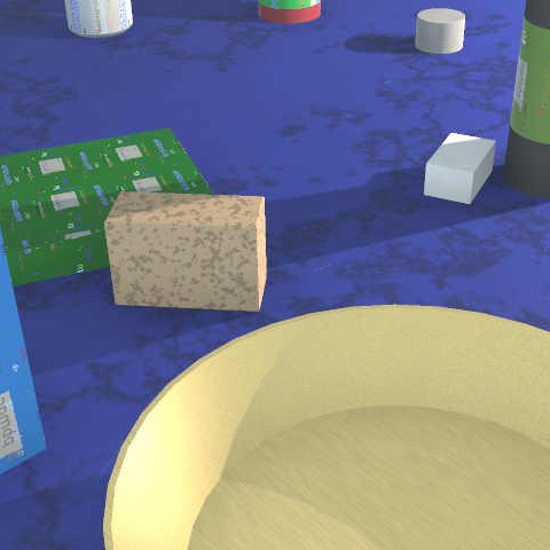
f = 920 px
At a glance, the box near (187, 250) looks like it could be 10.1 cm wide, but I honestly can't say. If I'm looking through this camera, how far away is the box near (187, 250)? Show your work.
True size: about 8.7 cm
Edges: (108, 248), (265, 254)
Apparent size = sqrt((265 - 108)^2 + (254 - 248)^2) = 157 px
Depth = focal length * true size / apparent size = 920 * 8.7 / 157 = 51.0 cm
